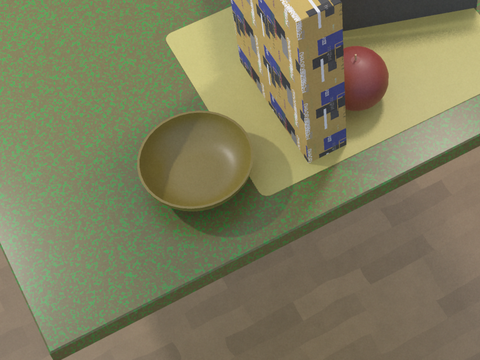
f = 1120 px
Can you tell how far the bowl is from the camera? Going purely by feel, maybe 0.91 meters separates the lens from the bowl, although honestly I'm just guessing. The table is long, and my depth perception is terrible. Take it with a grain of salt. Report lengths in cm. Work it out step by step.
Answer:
True size ≈ 14.2 cm
Endpoints: (137, 161), (252, 161)
Size in the image = 252 − 137 = 115 px
Distance = focal length × true size ÷ size in the image = 1120 × 14.2 ÷ 115 = 138.3 cm
